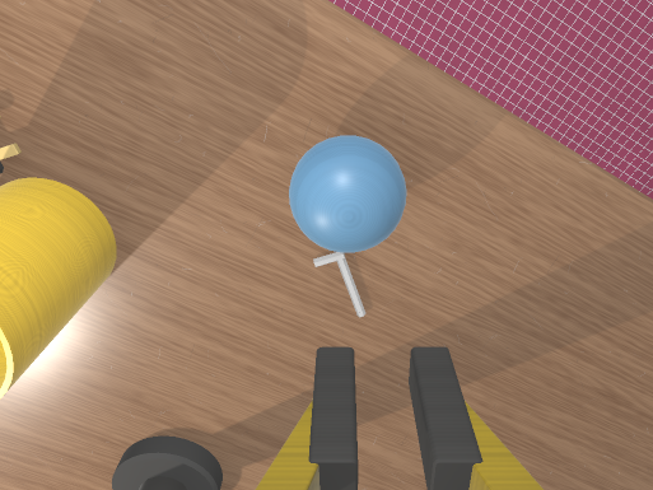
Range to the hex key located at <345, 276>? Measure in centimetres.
32.4
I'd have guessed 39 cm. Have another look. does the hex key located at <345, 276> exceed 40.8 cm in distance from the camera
no
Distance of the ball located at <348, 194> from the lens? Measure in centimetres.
23.6
